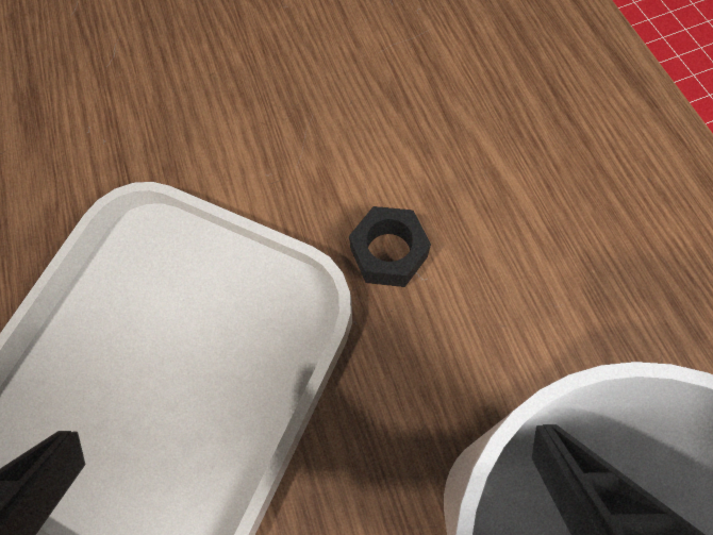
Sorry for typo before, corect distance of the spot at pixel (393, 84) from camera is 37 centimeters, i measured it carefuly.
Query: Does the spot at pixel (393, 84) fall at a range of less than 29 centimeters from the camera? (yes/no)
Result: no
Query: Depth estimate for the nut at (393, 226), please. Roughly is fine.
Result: around 31 centimeters
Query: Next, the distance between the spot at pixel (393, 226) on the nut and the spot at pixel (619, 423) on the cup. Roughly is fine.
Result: around 17 centimeters
